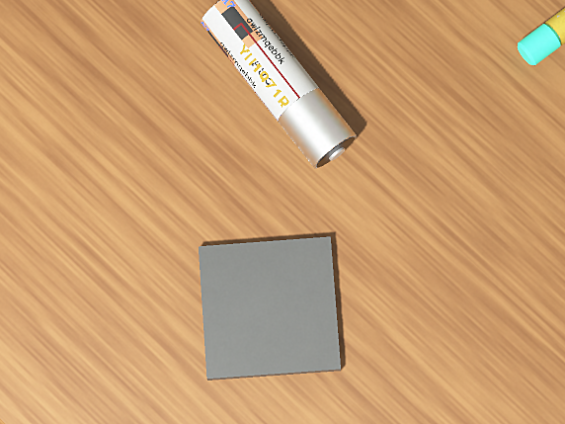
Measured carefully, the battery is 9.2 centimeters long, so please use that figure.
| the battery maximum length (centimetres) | 9.2 |
